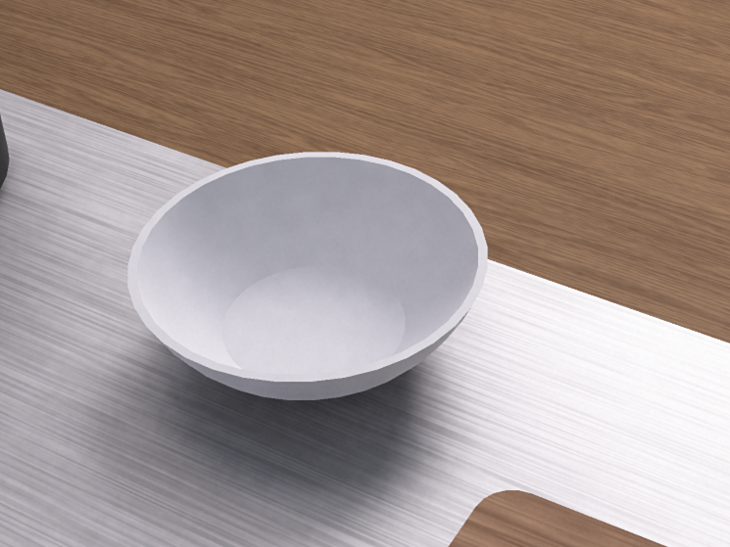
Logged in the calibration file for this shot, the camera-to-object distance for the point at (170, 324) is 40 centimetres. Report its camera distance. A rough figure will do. 40 centimetres
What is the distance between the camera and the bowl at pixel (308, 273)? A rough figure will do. around 43 centimetres
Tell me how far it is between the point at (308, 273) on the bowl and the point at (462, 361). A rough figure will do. around 5 centimetres
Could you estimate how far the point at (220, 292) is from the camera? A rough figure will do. around 42 centimetres
